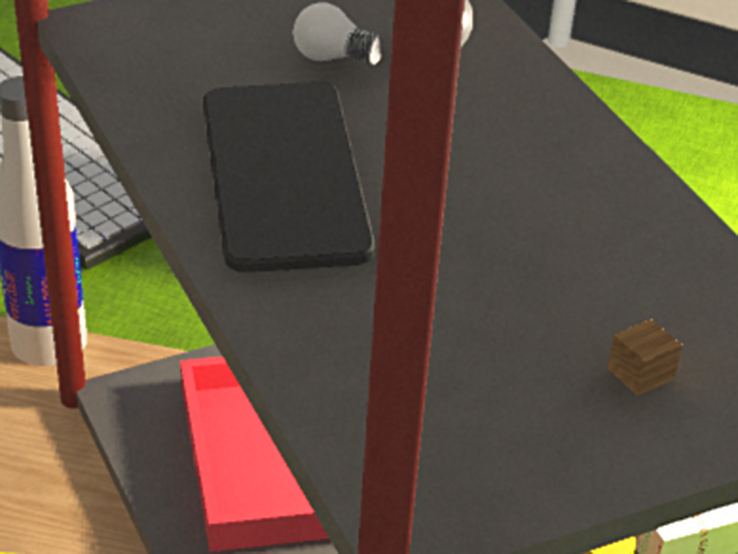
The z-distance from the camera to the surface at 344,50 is 96 cm.
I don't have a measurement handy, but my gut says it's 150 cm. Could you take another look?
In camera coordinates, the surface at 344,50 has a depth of 96 cm.
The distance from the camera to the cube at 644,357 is 75 cm.
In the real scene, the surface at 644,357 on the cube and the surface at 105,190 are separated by 74 cm, point to point.
